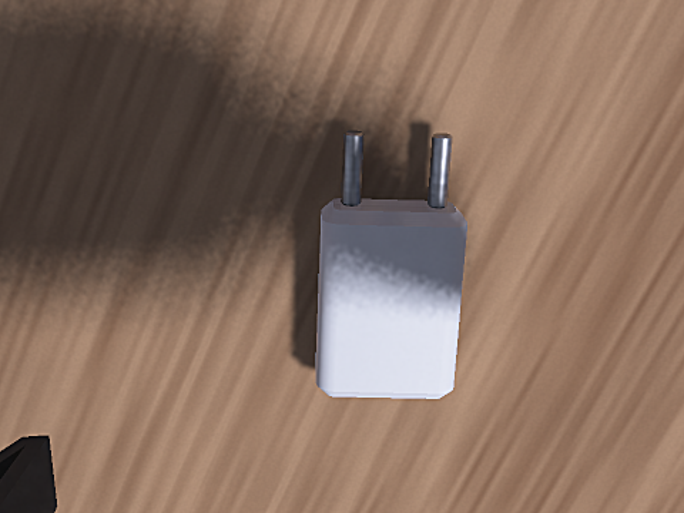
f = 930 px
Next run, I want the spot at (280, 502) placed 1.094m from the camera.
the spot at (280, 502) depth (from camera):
0.235m
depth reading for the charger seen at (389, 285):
0.202m
